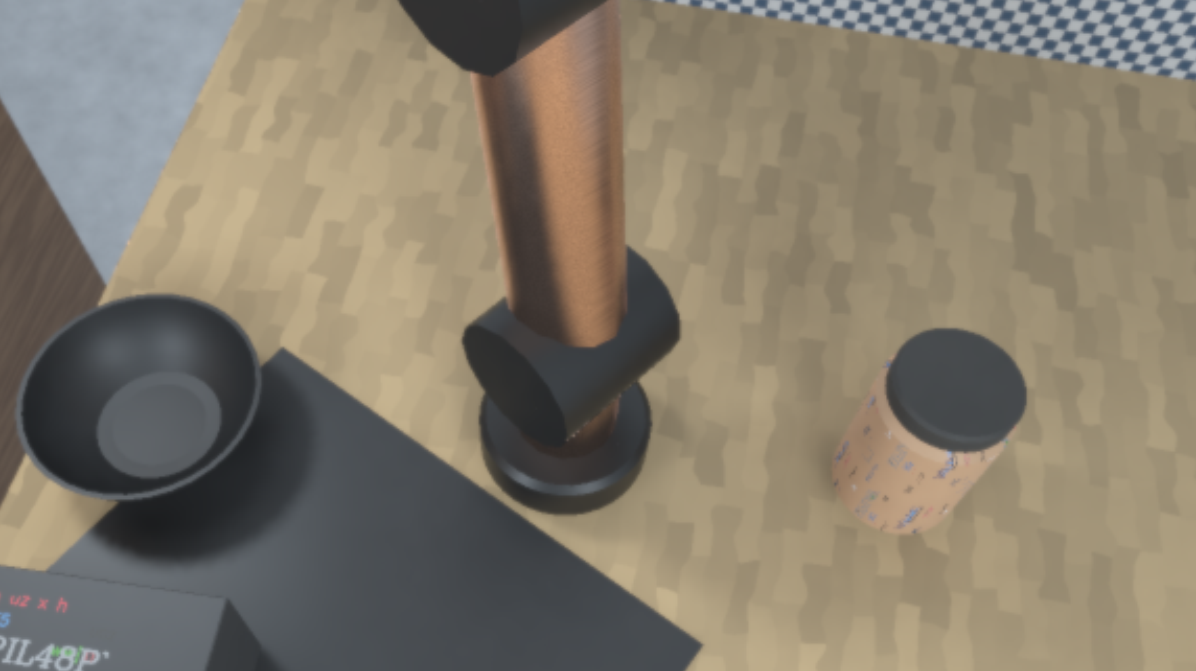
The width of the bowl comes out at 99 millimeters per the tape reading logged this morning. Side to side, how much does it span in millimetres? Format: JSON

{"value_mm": 99}

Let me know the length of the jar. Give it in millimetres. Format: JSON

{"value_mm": 88}

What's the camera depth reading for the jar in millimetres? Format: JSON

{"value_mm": 381}

